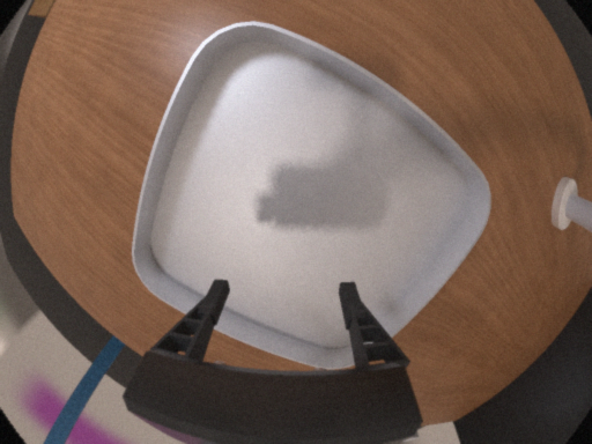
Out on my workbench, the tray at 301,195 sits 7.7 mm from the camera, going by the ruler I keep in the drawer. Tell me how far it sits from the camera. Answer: That 7.7 mm doesn't fit this picture. I'd estimate 184 mm.
